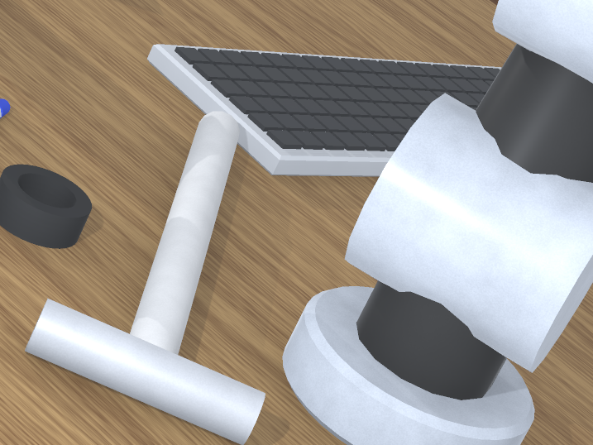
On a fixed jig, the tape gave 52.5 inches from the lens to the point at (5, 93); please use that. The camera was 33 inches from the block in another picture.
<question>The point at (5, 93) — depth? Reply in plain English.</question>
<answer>Along the camera's viewing axis, the point at (5, 93) is 52.5 inches out.</answer>
